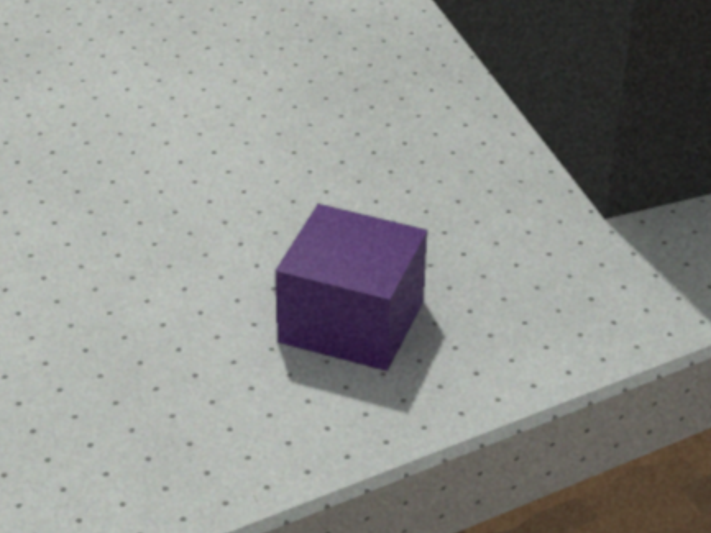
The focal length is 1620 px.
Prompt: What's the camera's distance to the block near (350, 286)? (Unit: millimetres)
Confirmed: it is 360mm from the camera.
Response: 360mm

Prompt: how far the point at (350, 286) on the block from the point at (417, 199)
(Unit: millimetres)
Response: about 66mm

